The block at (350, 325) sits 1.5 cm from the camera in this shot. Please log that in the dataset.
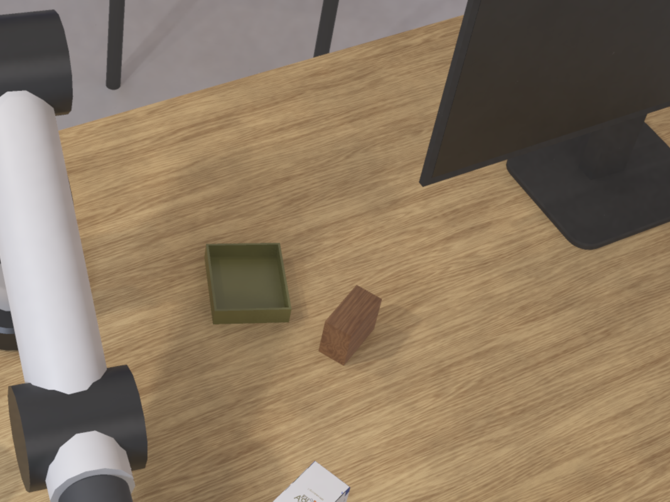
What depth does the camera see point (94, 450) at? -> 1.23 metres
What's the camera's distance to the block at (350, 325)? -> It looks closer to 1.5 metres, so I'd double-check that 1.5 cm.
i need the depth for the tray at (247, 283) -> 1.58 metres
